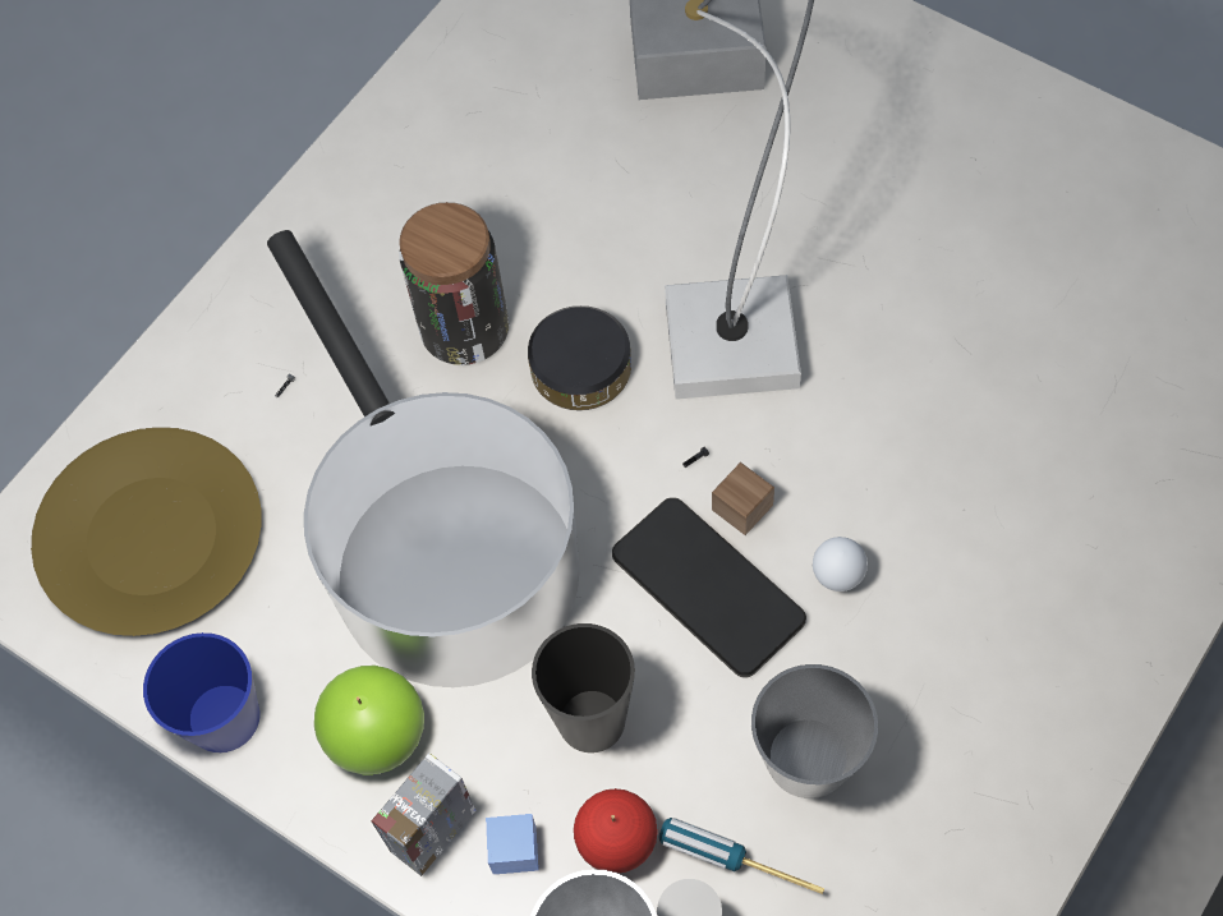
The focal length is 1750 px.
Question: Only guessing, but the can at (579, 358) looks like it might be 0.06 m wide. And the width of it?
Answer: 0.08 m

